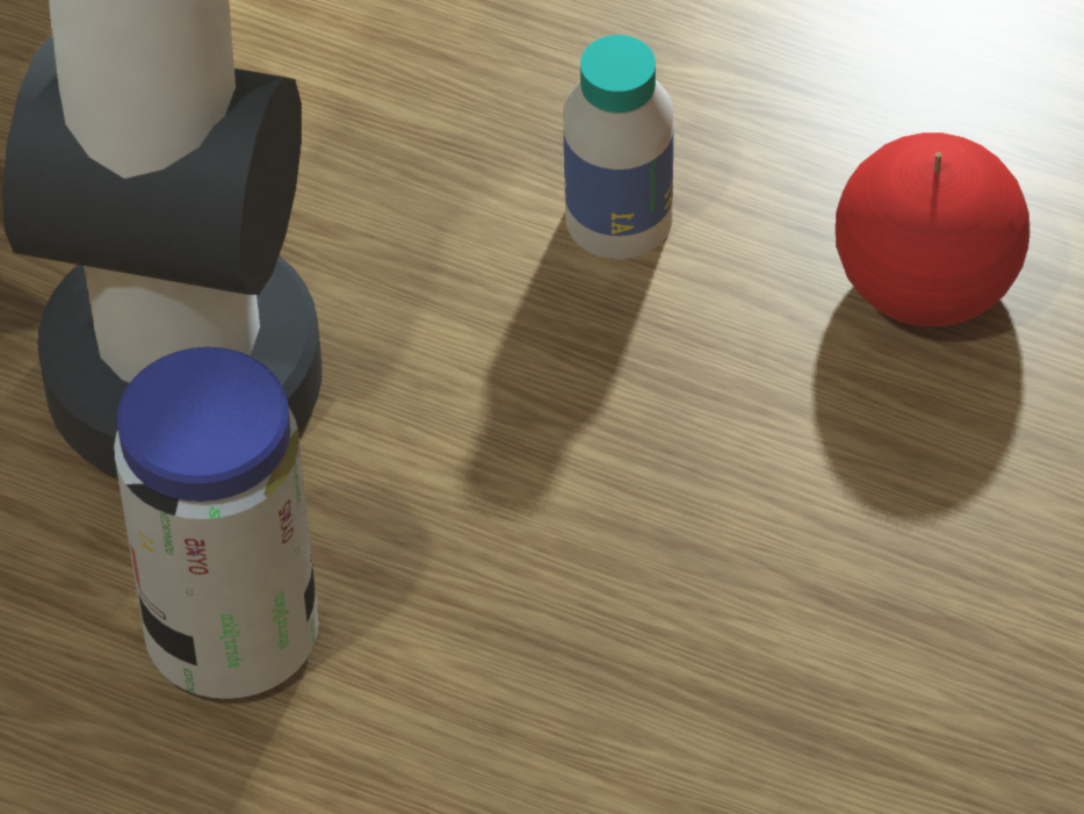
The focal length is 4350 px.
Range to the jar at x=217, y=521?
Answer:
5.1 ft
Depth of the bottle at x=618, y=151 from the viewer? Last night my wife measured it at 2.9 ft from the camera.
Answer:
2.9 ft
